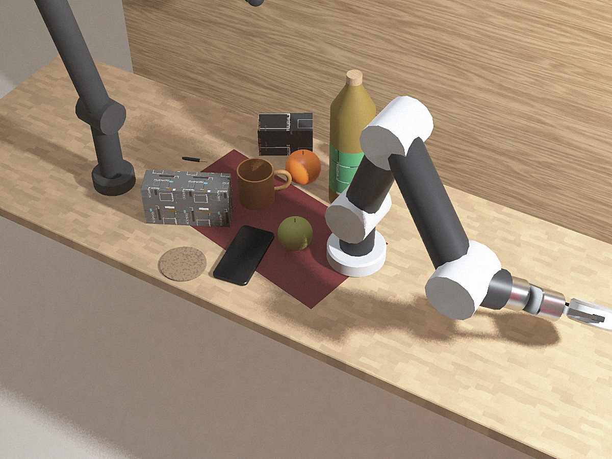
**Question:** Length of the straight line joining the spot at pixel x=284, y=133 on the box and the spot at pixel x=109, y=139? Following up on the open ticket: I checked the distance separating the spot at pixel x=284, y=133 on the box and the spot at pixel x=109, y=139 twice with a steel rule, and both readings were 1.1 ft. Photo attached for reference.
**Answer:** Measured point to point, the spot at pixel x=284, y=133 on the box and the spot at pixel x=109, y=139 are 1.1 ft apart.

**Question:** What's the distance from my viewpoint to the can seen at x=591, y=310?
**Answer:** The range from the camera to the can seen at x=591, y=310 is 4.5 ft.

